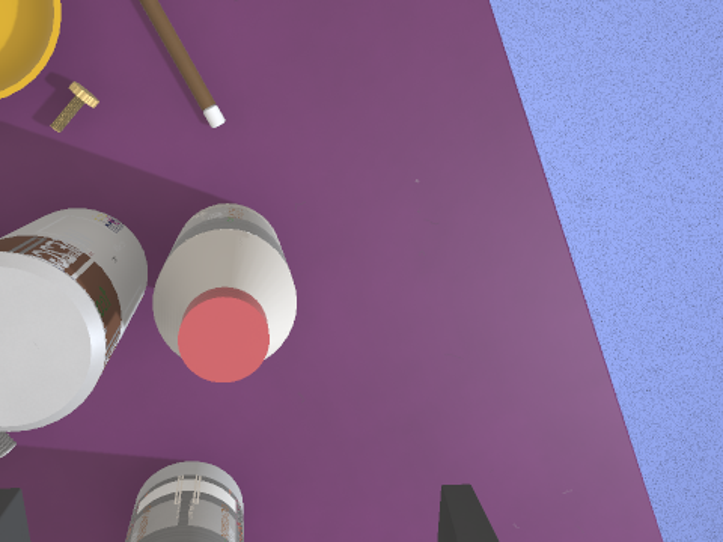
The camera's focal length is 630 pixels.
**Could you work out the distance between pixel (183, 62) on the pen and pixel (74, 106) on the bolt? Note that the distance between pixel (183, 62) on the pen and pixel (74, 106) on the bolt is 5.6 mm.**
That 5.6 mm doesn't fit this picture. I'd estimate 5.6cm.

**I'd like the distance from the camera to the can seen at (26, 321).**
21.3cm

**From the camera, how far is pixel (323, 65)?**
33cm

